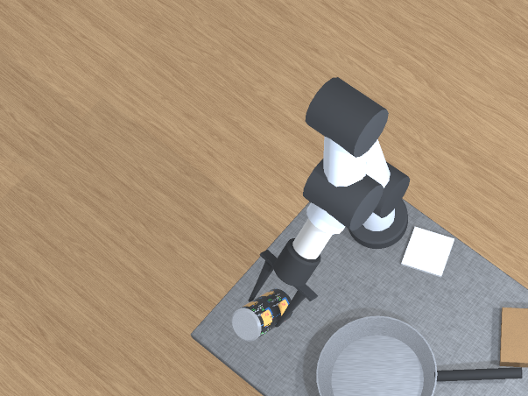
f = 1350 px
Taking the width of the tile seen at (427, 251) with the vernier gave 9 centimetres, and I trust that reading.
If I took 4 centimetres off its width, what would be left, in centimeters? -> 5
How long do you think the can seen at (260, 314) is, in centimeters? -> 13
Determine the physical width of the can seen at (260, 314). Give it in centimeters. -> 7
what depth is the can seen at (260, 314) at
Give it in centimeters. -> 257
